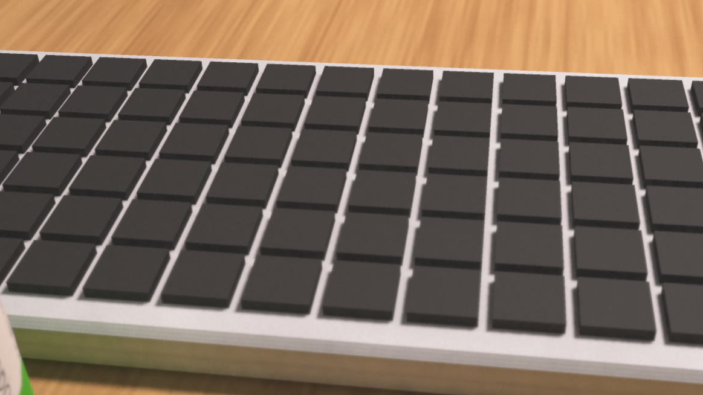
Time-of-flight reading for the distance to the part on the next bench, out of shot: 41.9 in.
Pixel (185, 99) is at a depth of 11.5 in.
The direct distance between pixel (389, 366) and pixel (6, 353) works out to 3.2 in.
